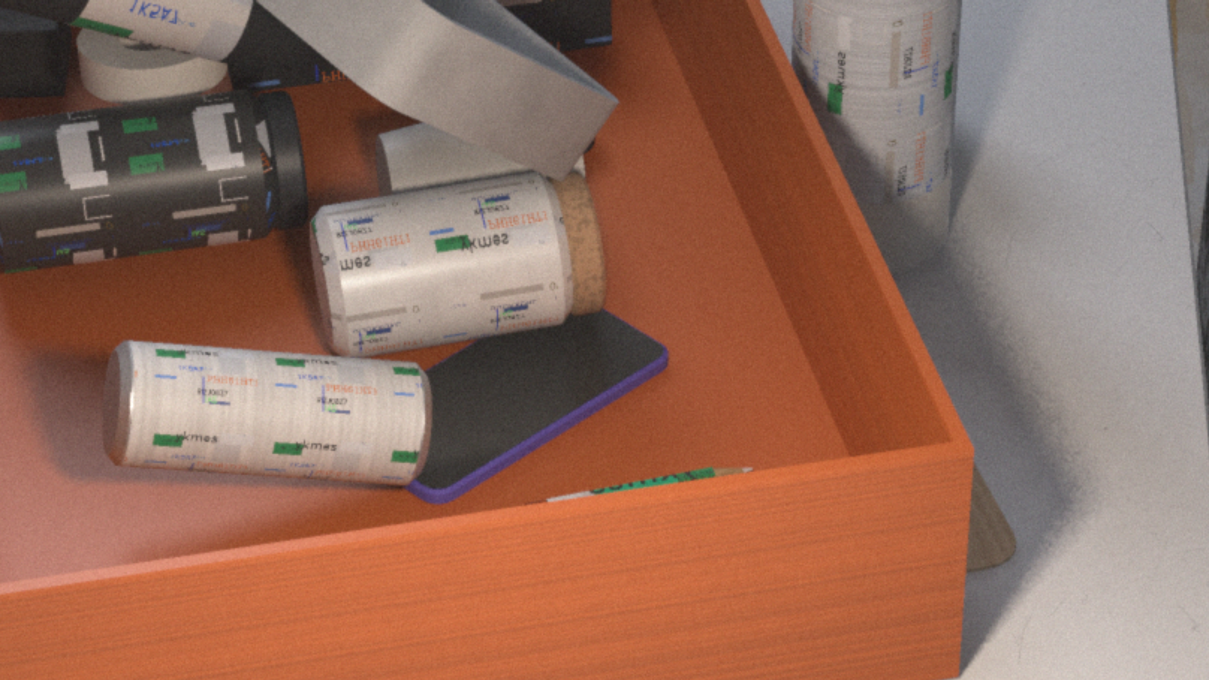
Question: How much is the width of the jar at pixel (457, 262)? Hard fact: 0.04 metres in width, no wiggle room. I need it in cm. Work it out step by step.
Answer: Physical span = 4.0 cm (your figure)
So the width is 4.0 cm.
